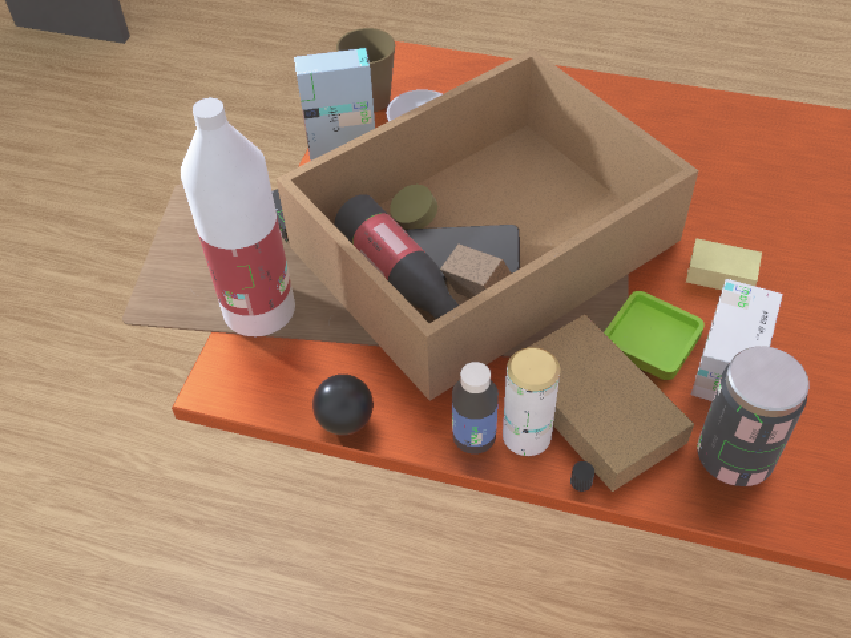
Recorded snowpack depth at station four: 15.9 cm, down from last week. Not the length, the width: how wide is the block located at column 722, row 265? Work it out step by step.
Depth ~ 120.2 cm
Endpoints: (719, 289), (728, 246)
Apparent span = sqrt((728 - 719)**2 + (289 - 246)**2) = 44 px
Focal length ~ 990 px
Physical span = depth * apparent span / focal length = 120.2 * 44 / 990 = 5.3 cm
